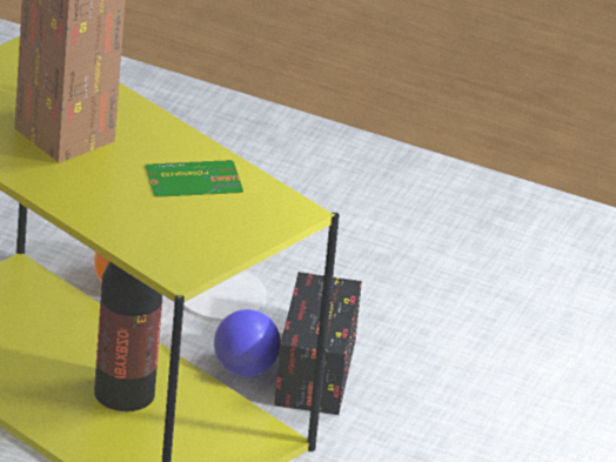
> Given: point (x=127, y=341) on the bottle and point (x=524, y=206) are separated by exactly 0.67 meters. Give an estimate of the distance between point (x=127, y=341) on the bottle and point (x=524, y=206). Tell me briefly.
Straight line: 0.67 meters.
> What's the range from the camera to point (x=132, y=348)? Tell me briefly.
5.69 meters from the camera.
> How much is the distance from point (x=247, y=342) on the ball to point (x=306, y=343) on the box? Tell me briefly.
Straight line: 0.07 meters.
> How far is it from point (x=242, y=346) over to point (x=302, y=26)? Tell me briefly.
2.31 meters
